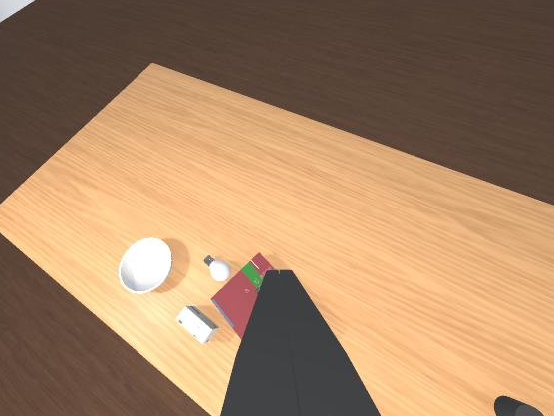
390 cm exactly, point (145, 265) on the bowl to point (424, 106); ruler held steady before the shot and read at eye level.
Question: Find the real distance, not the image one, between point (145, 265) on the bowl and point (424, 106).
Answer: 390 cm

